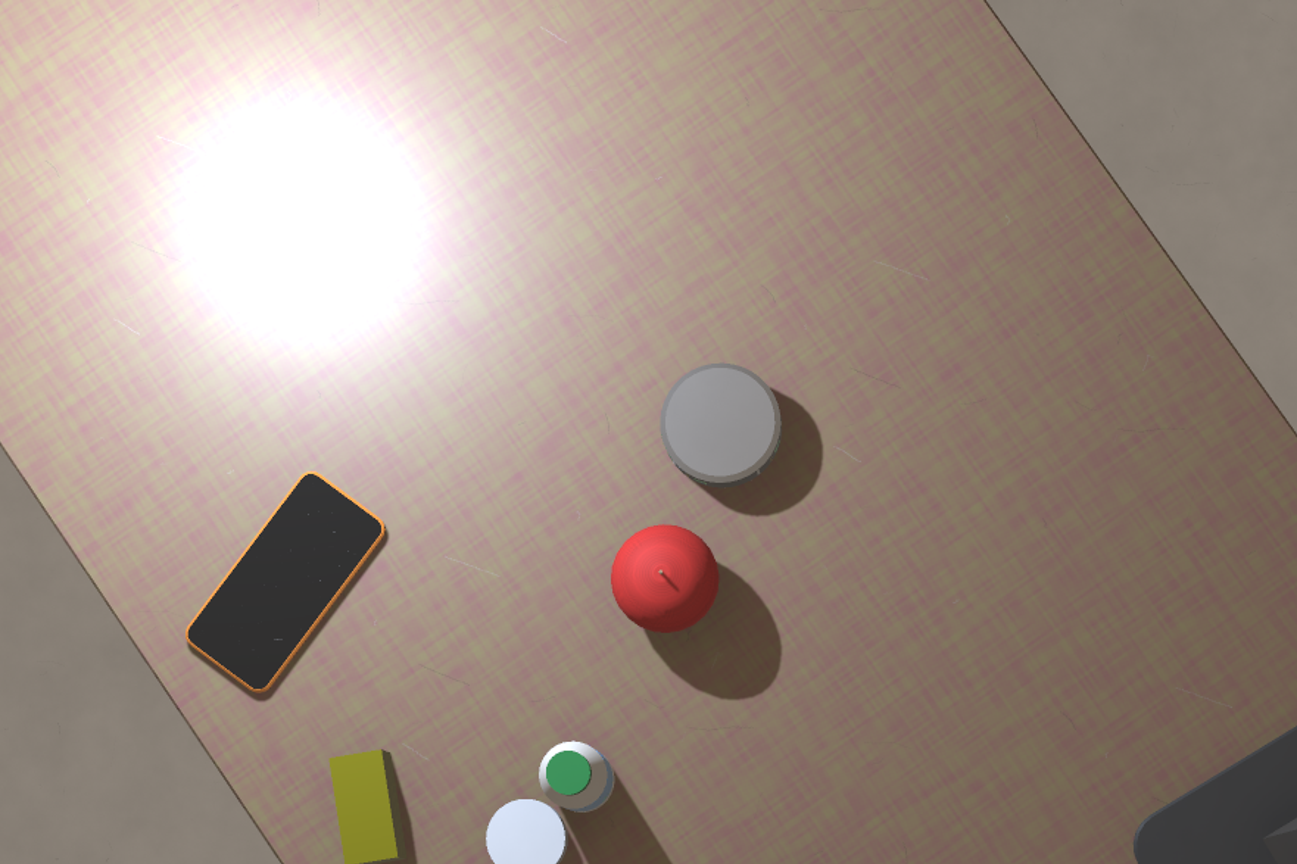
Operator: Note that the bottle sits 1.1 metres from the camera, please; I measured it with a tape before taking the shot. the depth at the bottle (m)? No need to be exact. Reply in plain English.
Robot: The stated value is 1.1 metres.
